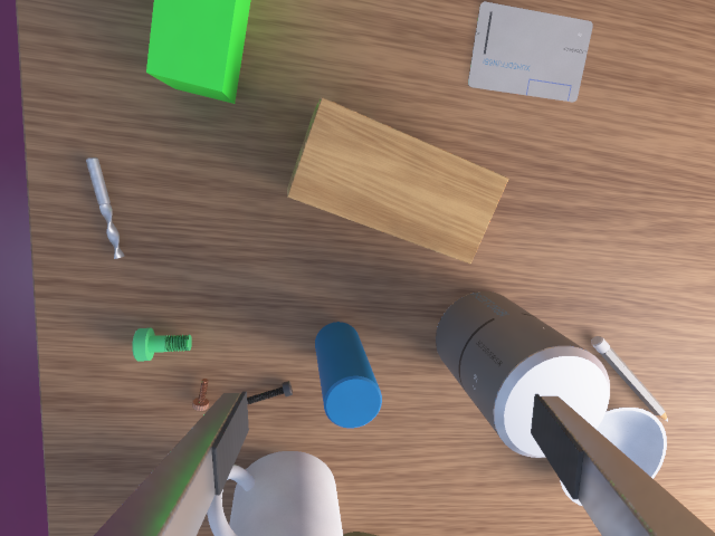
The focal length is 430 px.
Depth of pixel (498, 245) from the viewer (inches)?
13.2
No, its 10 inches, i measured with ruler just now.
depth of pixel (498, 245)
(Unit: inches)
10
